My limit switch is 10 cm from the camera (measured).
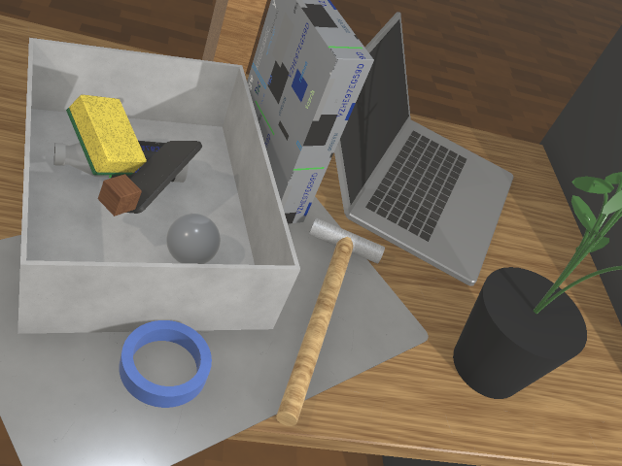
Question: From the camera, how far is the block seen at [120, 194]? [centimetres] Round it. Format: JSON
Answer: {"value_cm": 83}

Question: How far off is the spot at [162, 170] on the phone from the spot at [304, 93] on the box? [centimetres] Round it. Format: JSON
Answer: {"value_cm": 21}

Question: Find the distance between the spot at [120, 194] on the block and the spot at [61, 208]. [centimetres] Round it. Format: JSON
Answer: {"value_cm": 14}

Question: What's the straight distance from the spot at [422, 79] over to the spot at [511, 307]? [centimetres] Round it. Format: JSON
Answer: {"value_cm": 270}

